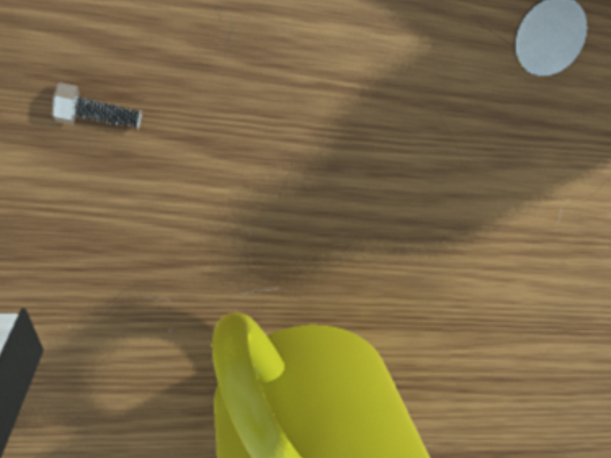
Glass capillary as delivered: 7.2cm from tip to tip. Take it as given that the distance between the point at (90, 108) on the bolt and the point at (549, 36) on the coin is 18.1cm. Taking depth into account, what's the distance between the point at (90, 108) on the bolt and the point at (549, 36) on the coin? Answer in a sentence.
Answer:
The segment joining the point at (90, 108) on the bolt and the point at (549, 36) on the coin has a length of 18.1cm.
